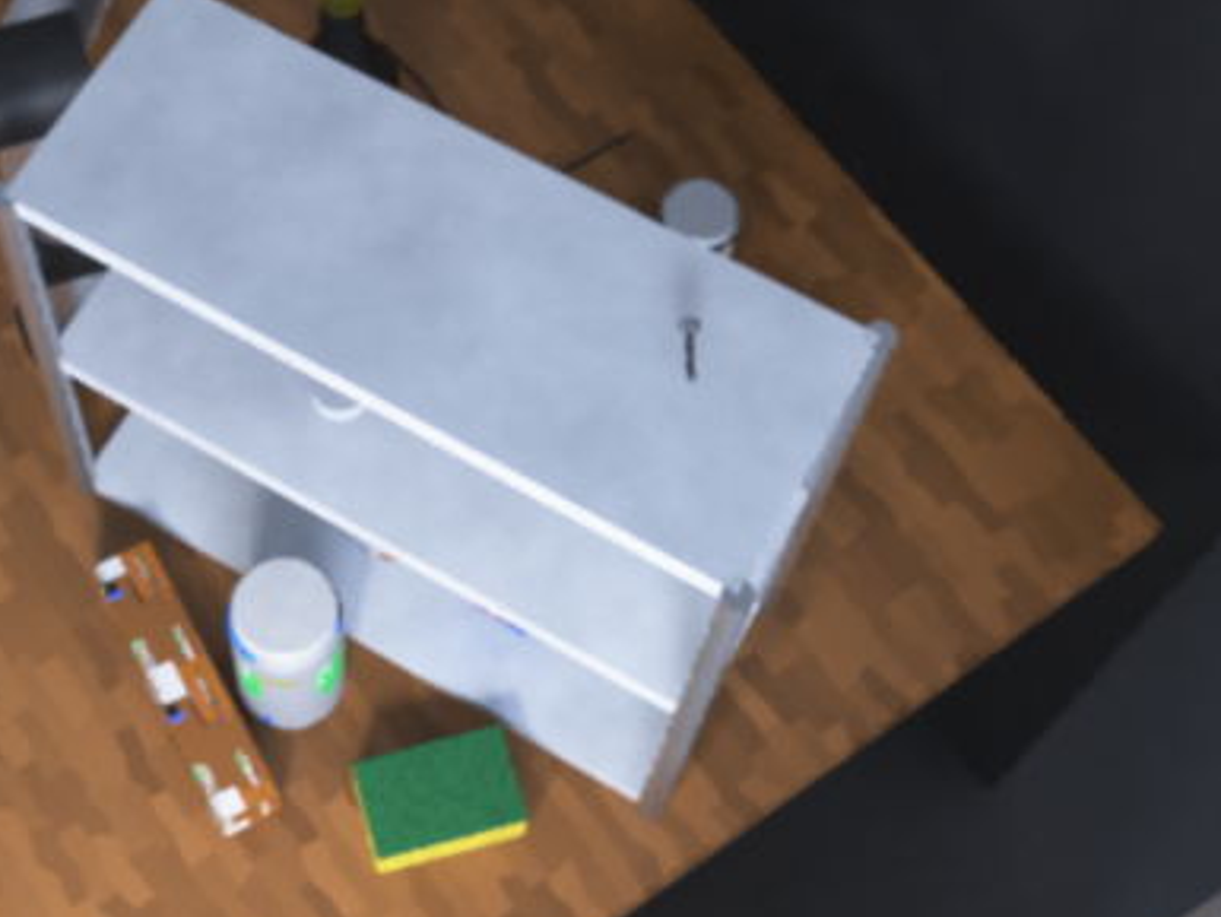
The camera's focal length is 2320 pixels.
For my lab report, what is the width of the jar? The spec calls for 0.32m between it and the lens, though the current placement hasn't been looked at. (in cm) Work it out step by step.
Distance from the camera ≈ 141.9 cm
Endpoints: (234, 646), (341, 638)
Size in pixels = √((341 - 234)² + (646 - 638)²) = 107 px
Actual size = distance from the camera · size in pixels / focal length = 141.9 · 107 / 2320 = 6.5 cm
